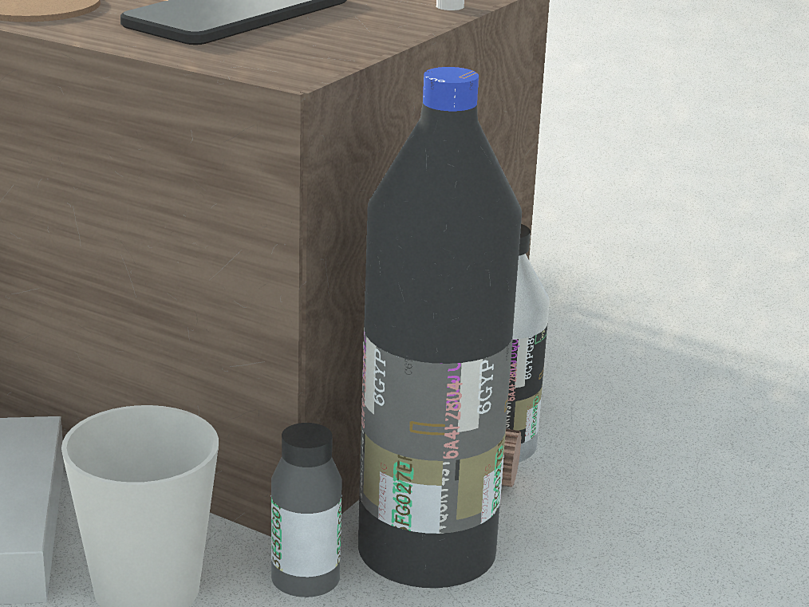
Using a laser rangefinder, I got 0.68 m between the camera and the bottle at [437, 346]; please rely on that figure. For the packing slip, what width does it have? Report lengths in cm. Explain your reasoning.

Depth ≈ 68.0 cm (as stated)
Endpoints: (364, 325), (512, 329)
Size in pixels = √((512 − 364)² + (329 − 325)²) = 148 px
Focal length ≈ 1540 px
Real size = depth × size in pixels ÷ focal length = 68.0 × 148 ÷ 1540 = 6.5 cm
